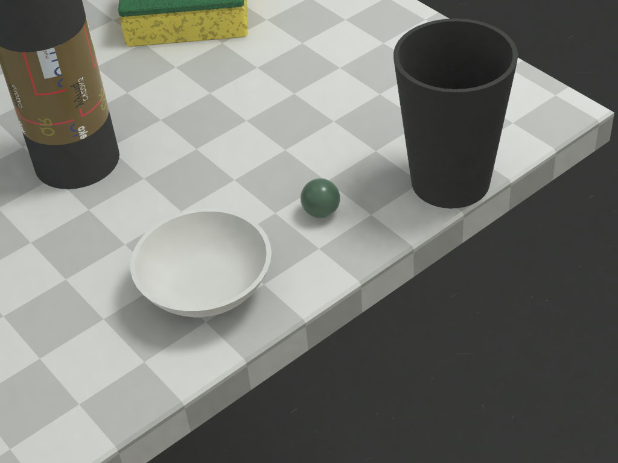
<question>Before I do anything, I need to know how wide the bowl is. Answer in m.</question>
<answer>About 0.085 metres.</answer>
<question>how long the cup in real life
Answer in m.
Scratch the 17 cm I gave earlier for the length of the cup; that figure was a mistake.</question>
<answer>About 0.119 metres.</answer>
